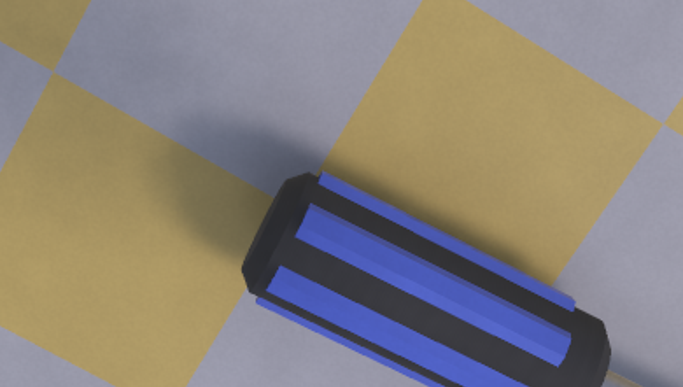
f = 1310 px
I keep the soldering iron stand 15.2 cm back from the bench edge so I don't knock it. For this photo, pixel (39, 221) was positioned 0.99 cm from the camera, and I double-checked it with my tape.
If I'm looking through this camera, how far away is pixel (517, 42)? Roughly 23.9 cm.
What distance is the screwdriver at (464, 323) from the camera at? Roughly 22.9 cm.
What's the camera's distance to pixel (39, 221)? I think there's been a mix-up: it looks like 25.3 cm, not 0.99 cm.
